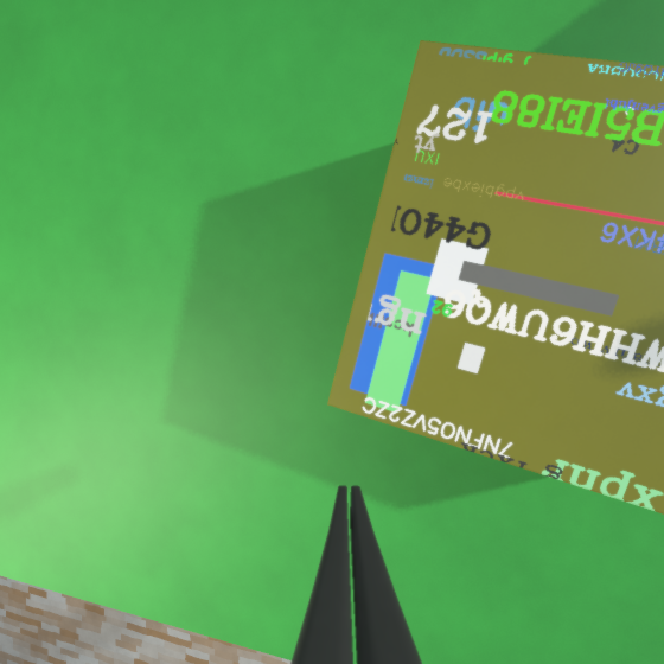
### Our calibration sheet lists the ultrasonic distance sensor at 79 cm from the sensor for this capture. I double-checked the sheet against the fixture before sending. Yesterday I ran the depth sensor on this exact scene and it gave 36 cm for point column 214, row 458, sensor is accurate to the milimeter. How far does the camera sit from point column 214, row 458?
Depth: 36 cm.

